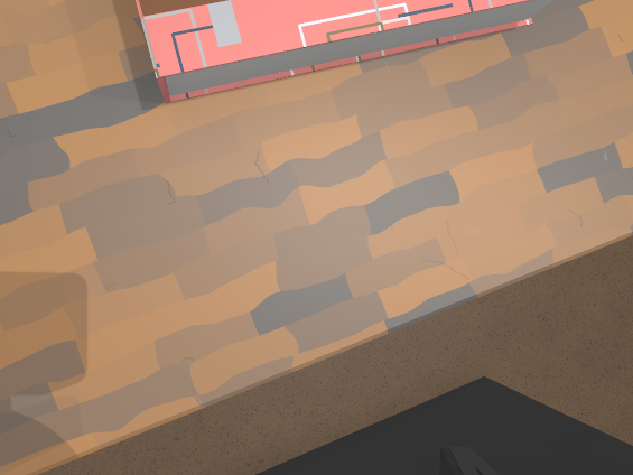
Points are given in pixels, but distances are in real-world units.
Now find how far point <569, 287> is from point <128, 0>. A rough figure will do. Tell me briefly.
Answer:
Looks like 37 inches.
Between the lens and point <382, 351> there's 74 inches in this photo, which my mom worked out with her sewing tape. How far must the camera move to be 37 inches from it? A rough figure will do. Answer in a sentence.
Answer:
Going by the figure you gave, it's 37 inches.
